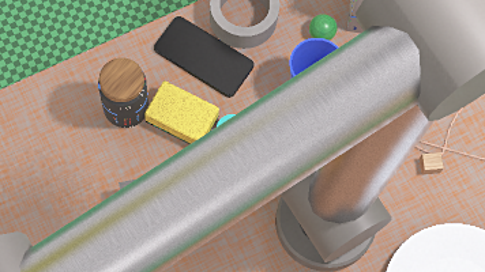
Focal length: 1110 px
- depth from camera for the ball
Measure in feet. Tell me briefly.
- Its depth is about 5.5 feet.
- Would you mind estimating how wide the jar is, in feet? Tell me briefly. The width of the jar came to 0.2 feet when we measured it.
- Based on your figure, 0.2 feet.
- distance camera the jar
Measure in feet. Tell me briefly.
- The camera is 4.8 feet from the jar.
